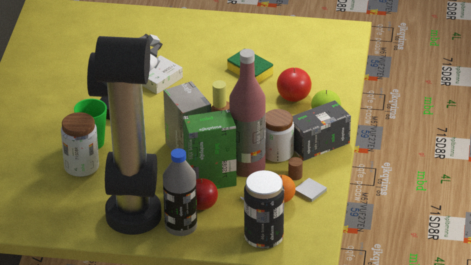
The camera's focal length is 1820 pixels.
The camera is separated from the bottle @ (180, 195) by 3.7 m.
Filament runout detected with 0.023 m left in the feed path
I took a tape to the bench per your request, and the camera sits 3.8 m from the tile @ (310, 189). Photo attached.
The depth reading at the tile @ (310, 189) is 3.8 m.
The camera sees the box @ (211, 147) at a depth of 3.7 m.
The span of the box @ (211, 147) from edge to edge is 0.1 m.
